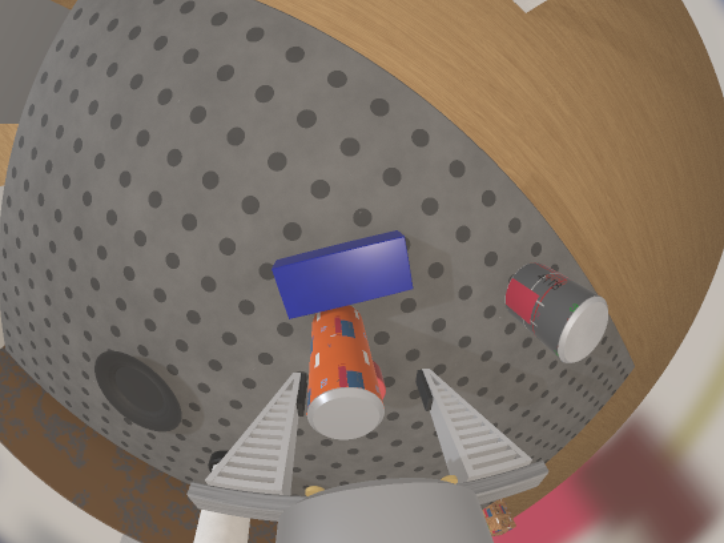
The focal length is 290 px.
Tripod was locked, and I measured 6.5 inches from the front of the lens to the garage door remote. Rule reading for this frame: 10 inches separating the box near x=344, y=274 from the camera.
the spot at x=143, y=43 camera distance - 6.8 inches
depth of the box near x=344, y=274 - 10 inches
